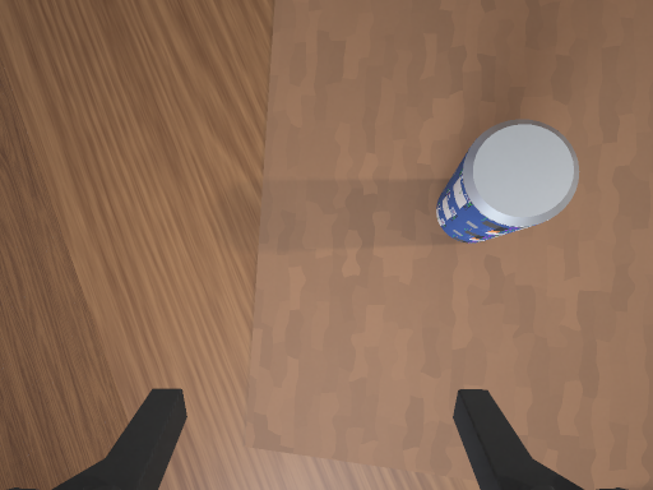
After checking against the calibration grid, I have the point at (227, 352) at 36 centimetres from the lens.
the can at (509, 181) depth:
19 centimetres
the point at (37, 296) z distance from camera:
125 centimetres
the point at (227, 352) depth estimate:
36 centimetres
